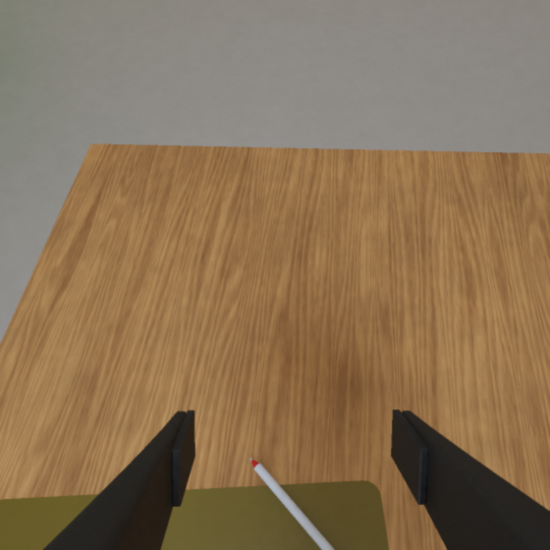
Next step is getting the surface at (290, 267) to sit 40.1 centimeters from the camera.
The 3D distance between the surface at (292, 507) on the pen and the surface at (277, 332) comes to 16.4 centimeters.
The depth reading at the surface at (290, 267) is 52.4 centimeters.
